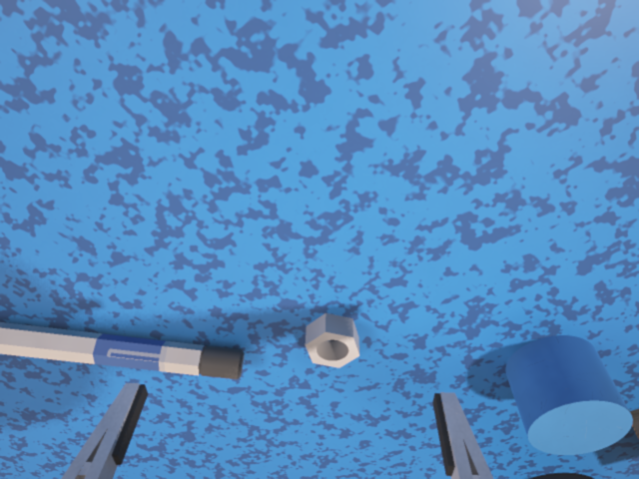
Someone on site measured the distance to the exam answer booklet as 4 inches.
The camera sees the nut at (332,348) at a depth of 6.5 inches.
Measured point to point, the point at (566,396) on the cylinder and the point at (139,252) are 5.4 inches apart.
